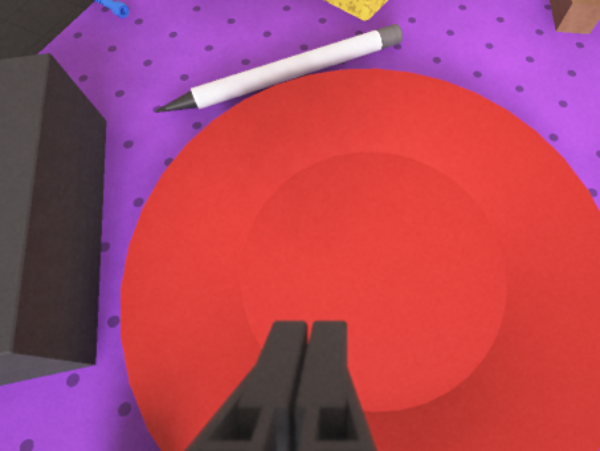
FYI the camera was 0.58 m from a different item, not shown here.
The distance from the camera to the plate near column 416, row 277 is 0.157 m.
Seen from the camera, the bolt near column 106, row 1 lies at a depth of 0.23 m.
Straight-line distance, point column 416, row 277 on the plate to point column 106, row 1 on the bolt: 0.22 m.
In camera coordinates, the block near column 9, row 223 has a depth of 0.137 m.
